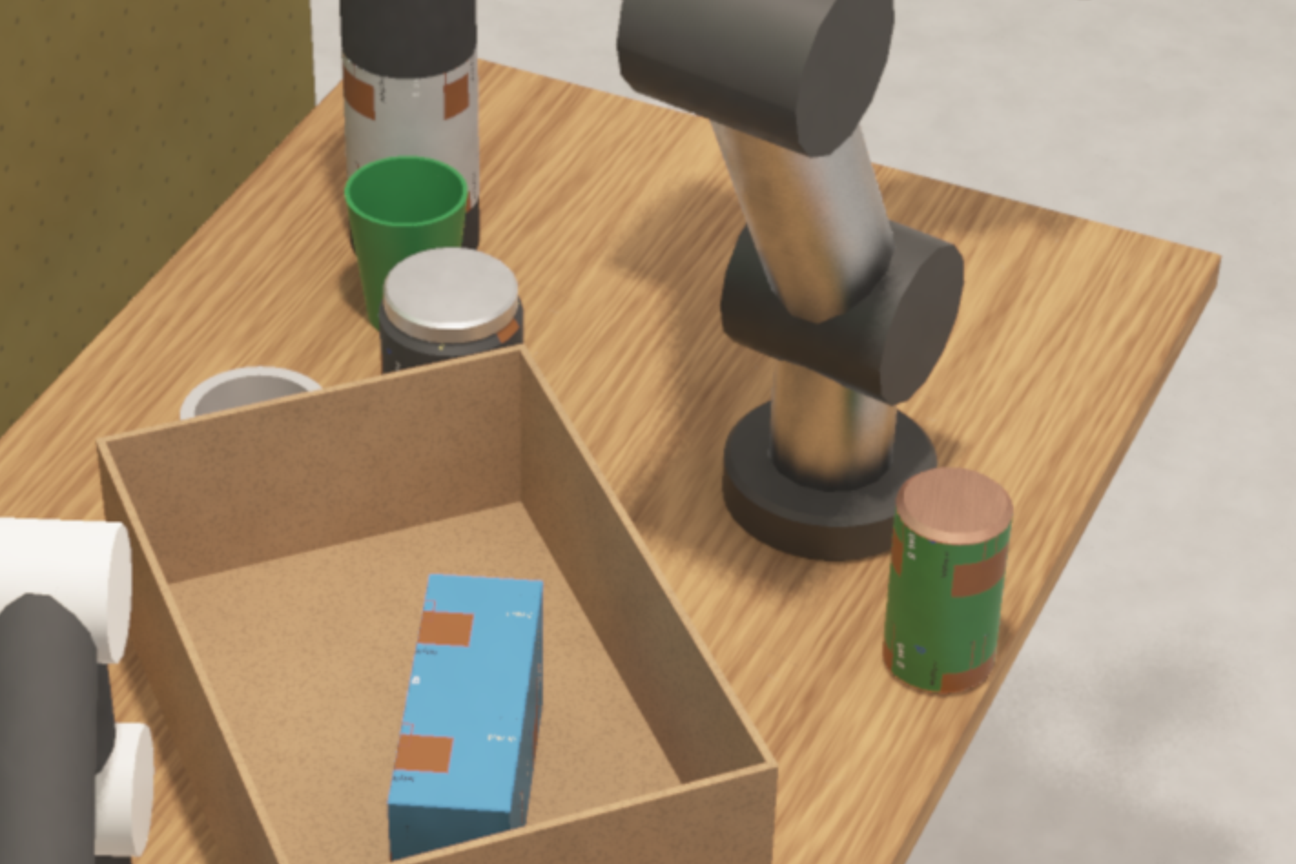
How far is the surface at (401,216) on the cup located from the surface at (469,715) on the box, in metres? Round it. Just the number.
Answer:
0.5
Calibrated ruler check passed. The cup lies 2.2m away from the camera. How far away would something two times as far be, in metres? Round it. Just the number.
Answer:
4.4
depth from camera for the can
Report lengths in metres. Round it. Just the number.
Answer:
1.9
